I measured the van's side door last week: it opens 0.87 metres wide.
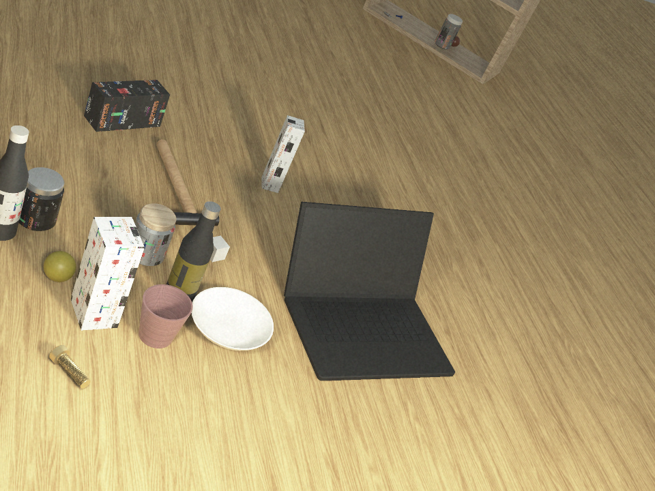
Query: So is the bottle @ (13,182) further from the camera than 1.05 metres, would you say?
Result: Yep.
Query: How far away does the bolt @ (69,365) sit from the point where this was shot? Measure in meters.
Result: 1.42 metres.
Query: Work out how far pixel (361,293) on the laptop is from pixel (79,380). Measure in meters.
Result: 0.67 metres.
